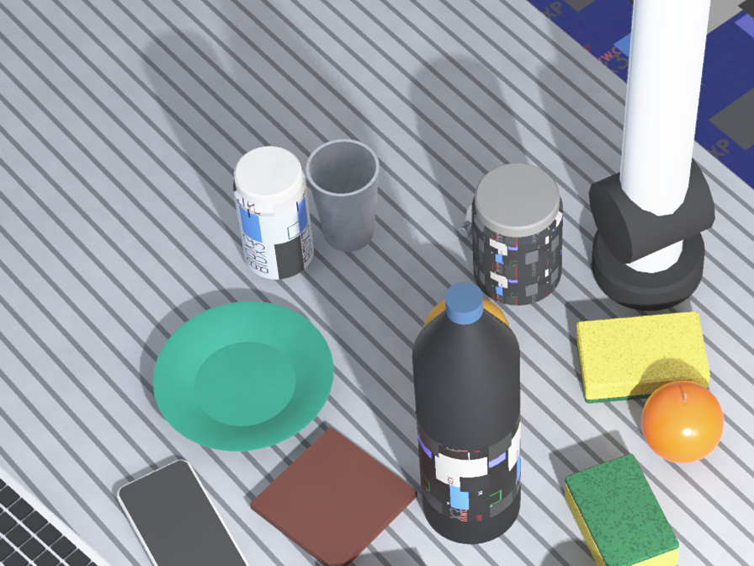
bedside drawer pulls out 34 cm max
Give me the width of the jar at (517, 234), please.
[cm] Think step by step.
Depth: about 214.3 cm
Endpoints: (472, 234), (562, 234)
Apparent span = 562 - 472 = 90 px
Focal length: about 2320 px
Real span = depth * apparent span / focal length = 214.3 * 90 / 2320 = 8.3 cm
